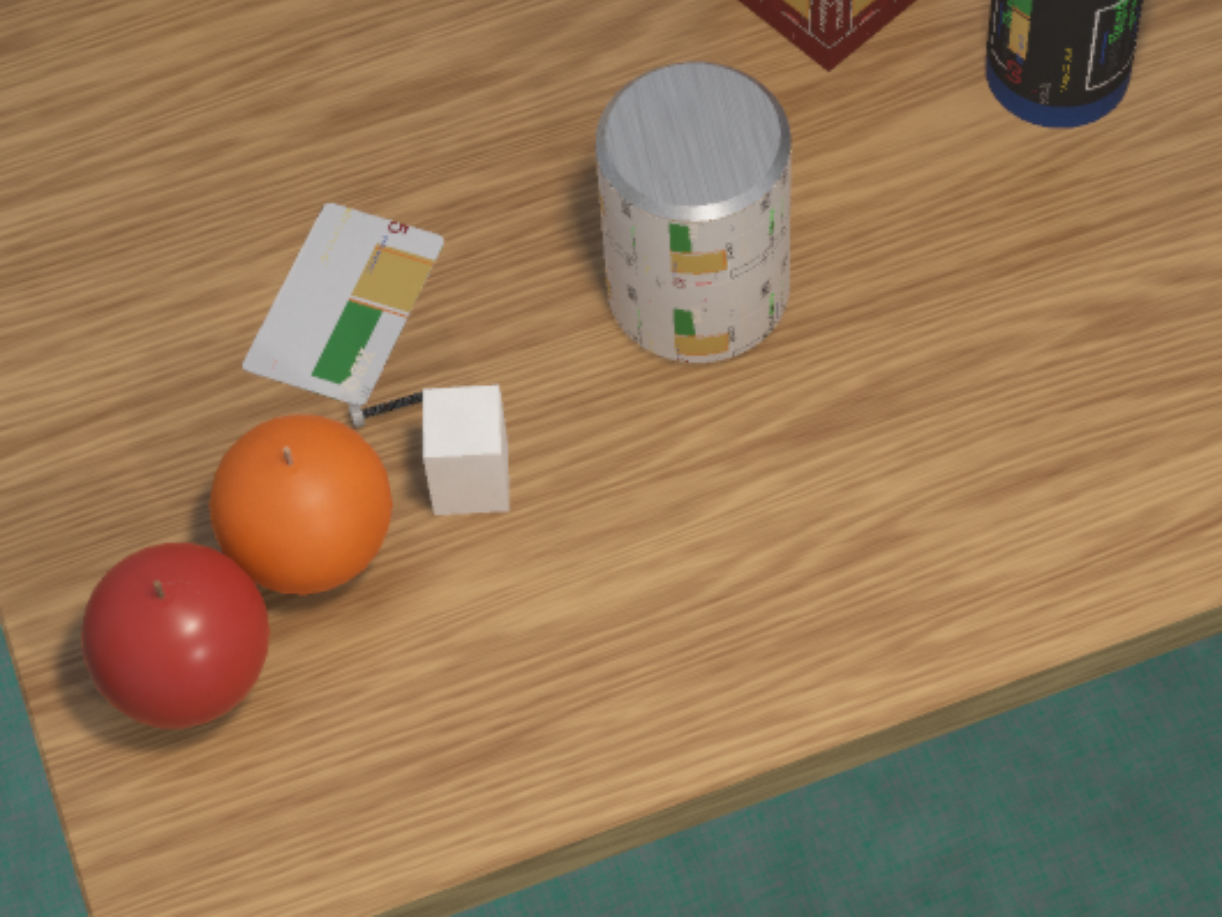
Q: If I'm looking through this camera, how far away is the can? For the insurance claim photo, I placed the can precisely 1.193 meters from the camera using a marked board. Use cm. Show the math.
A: Depth ≈ 119.3 cm (from the question)
So the depth is 119.3 cm.
